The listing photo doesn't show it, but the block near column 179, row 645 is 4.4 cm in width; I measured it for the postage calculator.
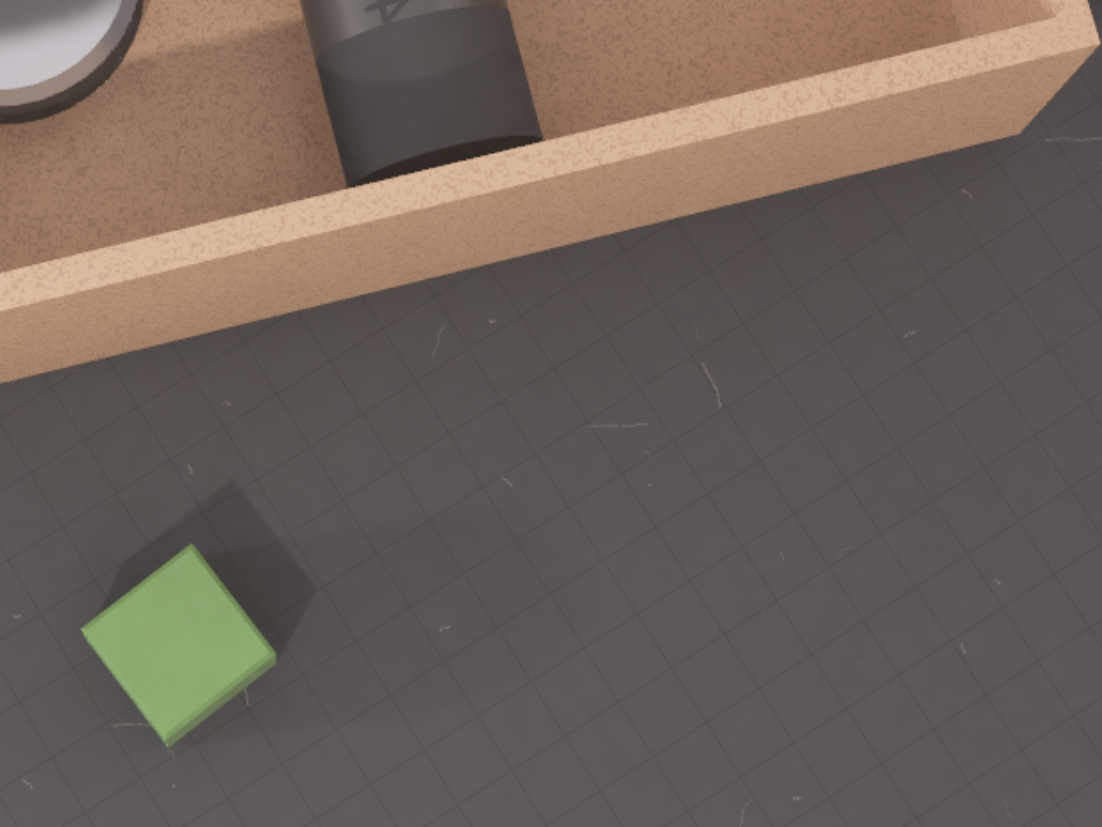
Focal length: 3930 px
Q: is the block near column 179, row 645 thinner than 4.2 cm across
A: No.
